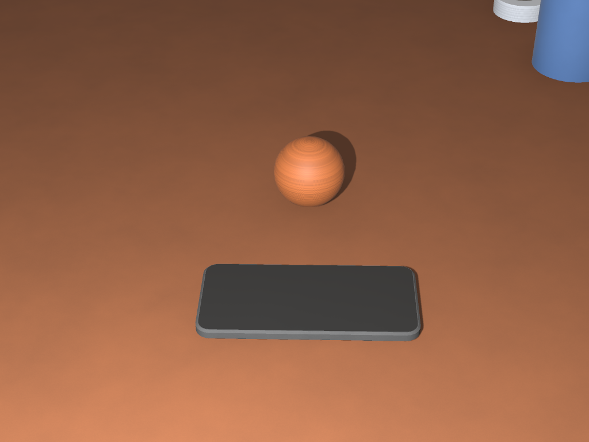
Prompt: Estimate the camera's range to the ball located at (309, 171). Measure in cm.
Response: 76.4

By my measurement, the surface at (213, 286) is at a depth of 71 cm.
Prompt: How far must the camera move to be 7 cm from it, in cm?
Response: 64

